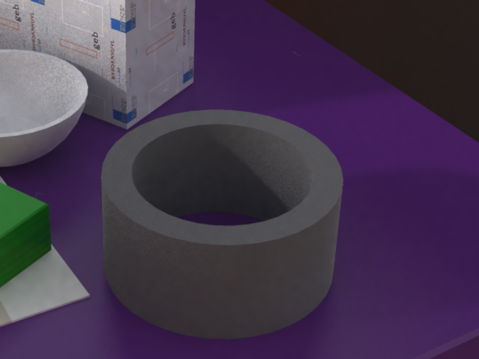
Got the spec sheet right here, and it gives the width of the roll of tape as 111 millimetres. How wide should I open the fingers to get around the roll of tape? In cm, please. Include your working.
Real size = 11.1 cm (your figure)
No estimate is needed, so the answer is 11.1 cm.
